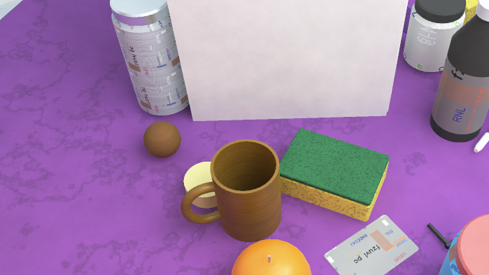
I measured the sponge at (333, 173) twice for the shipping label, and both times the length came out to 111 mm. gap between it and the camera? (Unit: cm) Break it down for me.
Real size ≈ 11.1 cm (from the question)
Endpoints: (283, 156), (379, 189)
Size in pixels = √((379 - 283)² + (189 - 156)²) = 102 px
Focal length ≈ 550 px
Distance from the camera = focal length × real size / size in pixels = 550 × 11.1 / 102 = 59.9 cm
